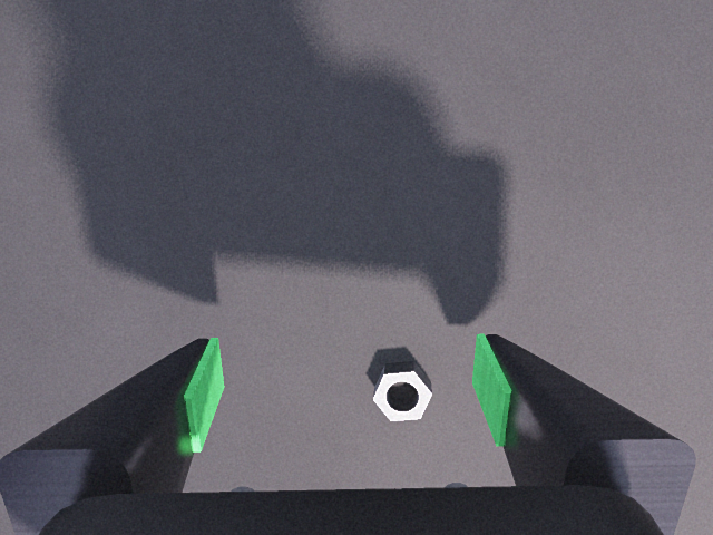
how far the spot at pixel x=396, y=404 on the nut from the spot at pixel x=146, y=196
Approx. 102 mm.
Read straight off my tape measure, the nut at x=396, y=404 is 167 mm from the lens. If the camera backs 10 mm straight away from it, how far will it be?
177 mm.
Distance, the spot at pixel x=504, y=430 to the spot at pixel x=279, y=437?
Approx. 86 mm.
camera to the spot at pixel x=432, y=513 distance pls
Approx. 76 mm.
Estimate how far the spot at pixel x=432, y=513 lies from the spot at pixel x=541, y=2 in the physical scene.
Approx. 130 mm.
